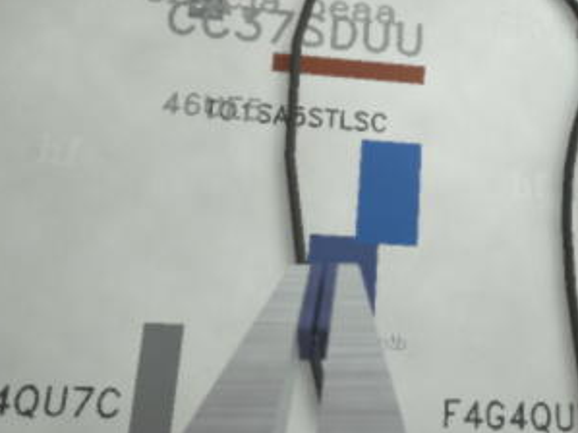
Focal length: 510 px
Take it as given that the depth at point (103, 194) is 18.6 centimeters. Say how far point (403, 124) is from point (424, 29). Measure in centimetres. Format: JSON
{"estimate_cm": 3.8}
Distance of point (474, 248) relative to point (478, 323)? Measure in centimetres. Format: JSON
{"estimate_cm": 2.5}
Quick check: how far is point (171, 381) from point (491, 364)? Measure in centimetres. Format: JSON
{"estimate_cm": 10.5}
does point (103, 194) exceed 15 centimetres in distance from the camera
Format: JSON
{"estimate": true}
